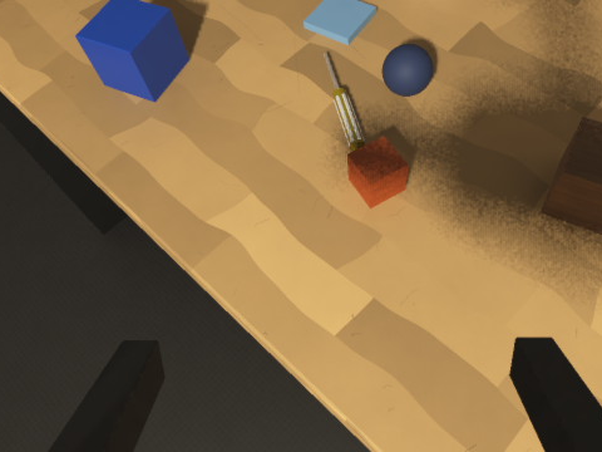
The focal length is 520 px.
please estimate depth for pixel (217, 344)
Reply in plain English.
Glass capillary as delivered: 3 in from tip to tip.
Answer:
It's 45 in away.
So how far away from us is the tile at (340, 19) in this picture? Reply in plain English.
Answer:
Its depth is about 18 in.
